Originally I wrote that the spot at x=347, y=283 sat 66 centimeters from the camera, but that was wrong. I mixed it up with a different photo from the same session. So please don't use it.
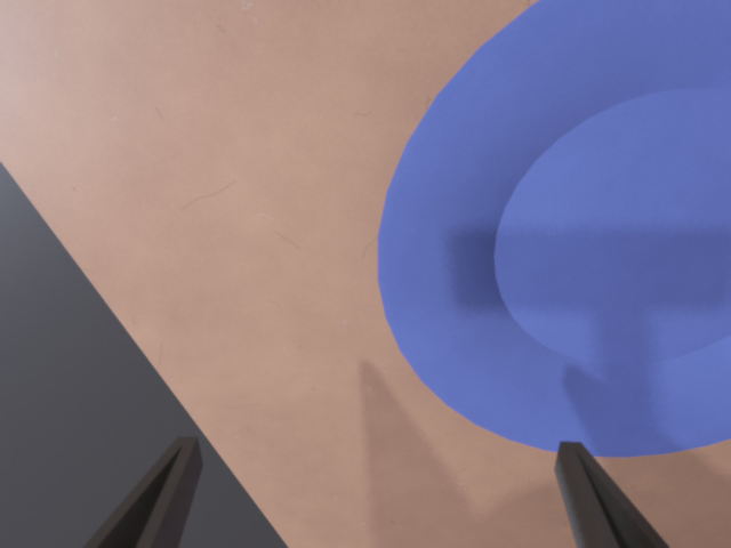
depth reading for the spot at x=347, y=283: 21 centimeters
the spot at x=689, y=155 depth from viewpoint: 18 centimeters
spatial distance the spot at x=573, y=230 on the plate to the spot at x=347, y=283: 8 centimeters
